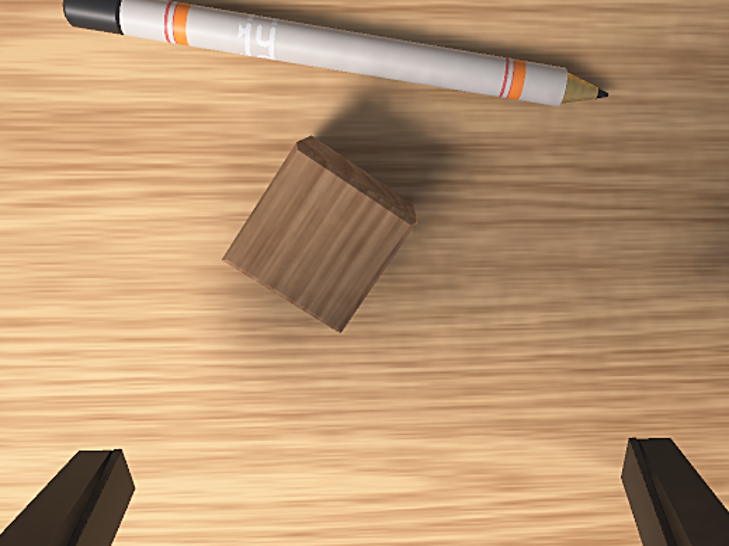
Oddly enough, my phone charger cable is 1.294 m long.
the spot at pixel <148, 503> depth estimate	0.205 m
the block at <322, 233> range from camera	0.152 m
